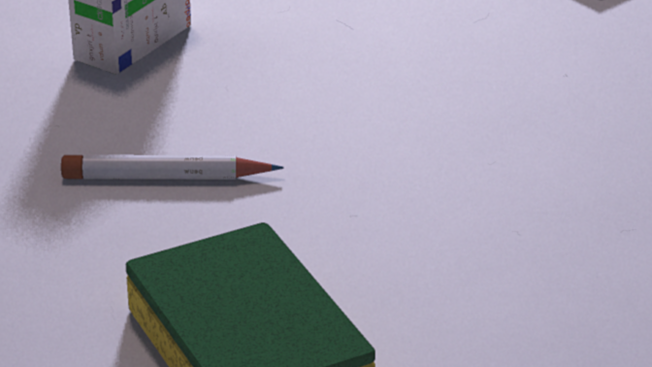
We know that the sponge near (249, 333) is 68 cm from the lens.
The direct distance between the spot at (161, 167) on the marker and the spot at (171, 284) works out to 10.4 cm.
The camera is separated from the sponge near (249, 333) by 68 cm.
